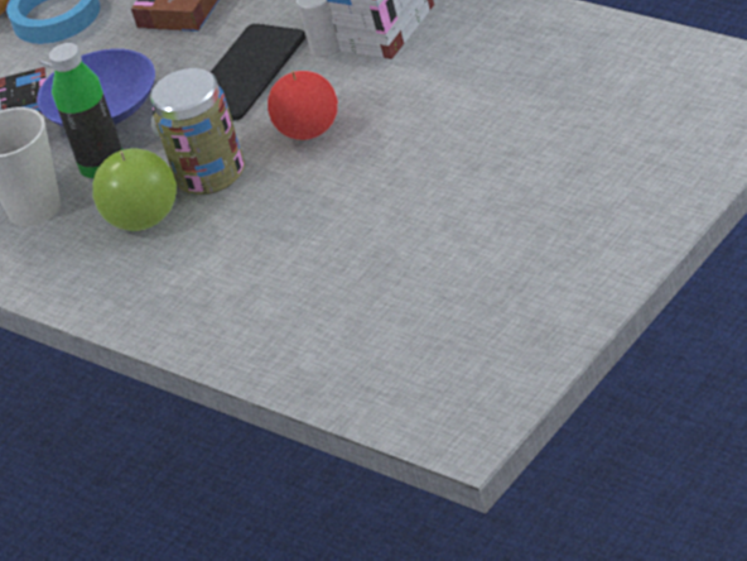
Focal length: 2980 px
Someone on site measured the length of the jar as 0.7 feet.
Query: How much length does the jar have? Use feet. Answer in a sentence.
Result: That's given as 0.7 feet.
